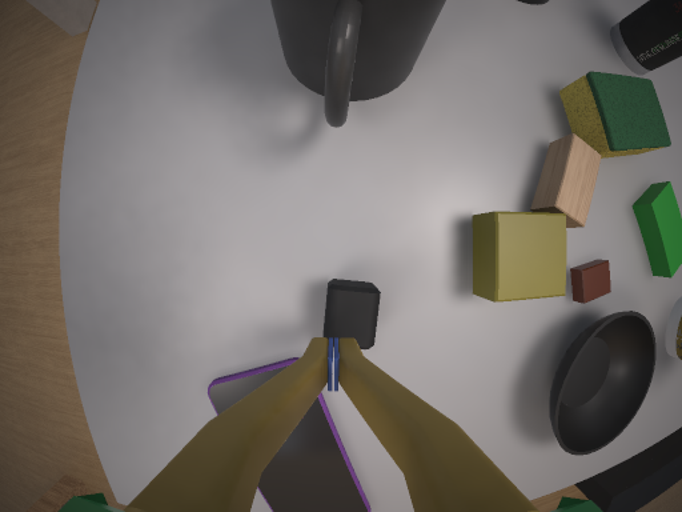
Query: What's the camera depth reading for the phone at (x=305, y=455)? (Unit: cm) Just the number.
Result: 19
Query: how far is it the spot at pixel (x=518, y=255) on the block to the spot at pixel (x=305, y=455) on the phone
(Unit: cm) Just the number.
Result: 18
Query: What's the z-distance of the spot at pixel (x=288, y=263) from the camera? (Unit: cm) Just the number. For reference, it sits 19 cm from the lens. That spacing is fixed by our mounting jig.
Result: 19
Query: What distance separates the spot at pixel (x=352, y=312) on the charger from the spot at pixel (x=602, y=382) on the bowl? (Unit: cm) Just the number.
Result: 22.6
